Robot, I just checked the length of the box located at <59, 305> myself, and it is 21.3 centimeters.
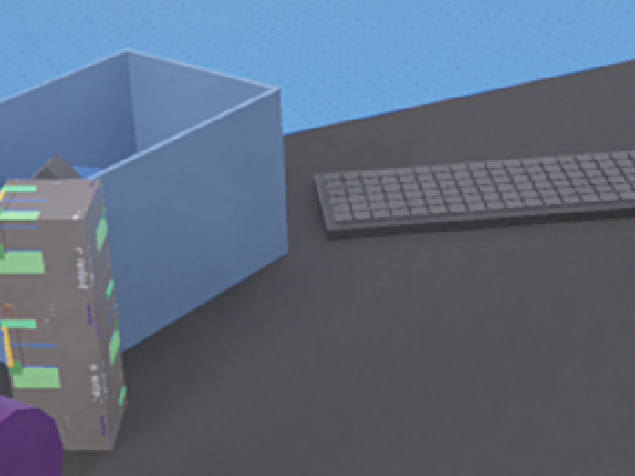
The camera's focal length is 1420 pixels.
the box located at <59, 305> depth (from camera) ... 104.3 centimeters
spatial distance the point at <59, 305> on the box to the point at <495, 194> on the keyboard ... 55.6 centimeters
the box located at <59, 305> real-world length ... 21.3 centimeters
